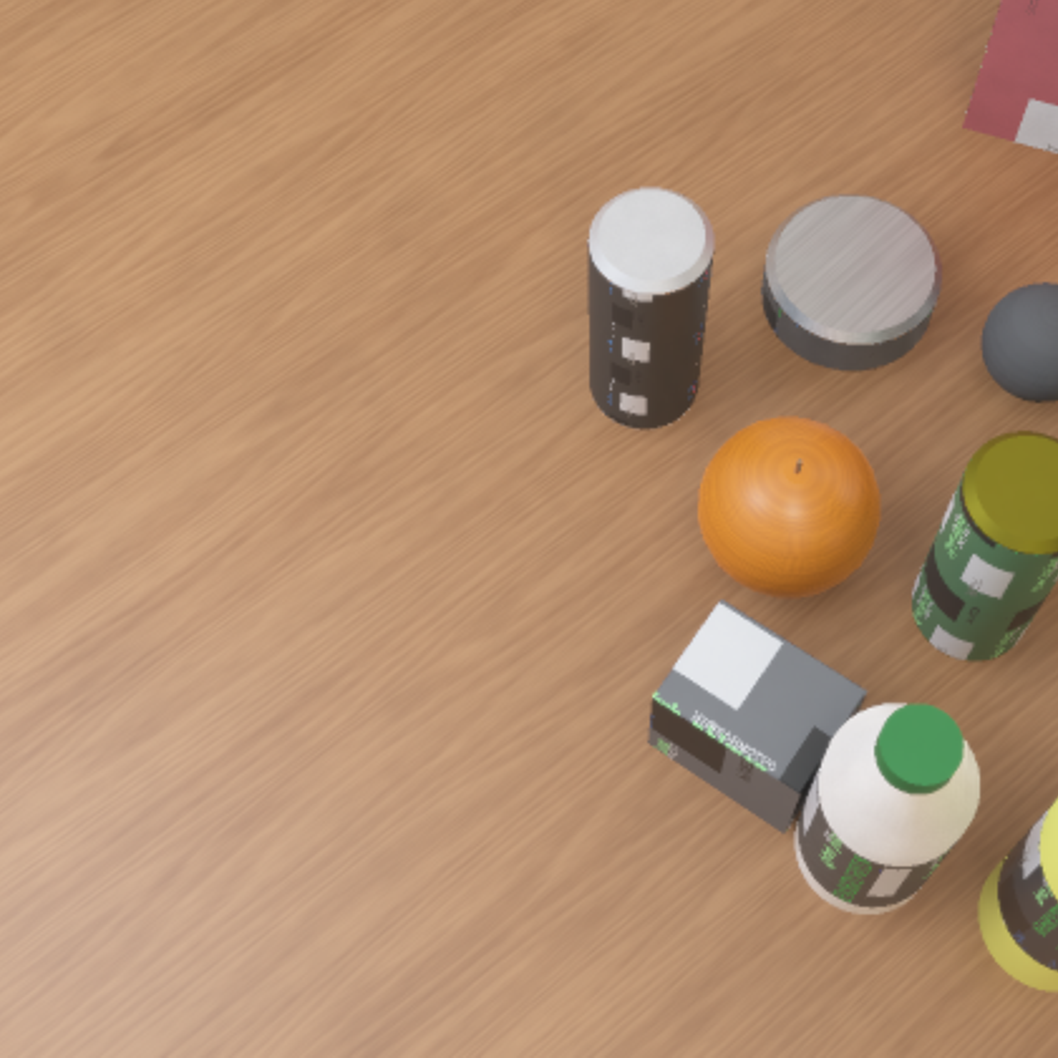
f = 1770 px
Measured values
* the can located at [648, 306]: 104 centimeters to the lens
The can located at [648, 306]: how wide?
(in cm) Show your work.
Distance = 104.0 cm (as stated)
Edge pixels: (590, 308), (706, 308)
Span in pixels = 706 - 590 = 116 px
Real span = distance * span in pixels / focal length = 104.0 * 116 / 1770 = 6.8 cm
